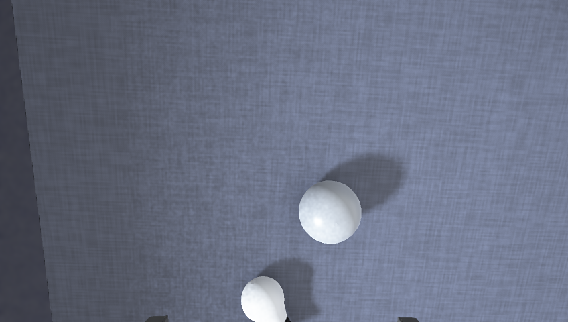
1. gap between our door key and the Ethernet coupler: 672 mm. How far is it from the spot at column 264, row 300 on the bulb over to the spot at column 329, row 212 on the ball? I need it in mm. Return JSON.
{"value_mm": 110}
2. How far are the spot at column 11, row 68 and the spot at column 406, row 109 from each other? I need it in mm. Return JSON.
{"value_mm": 730}
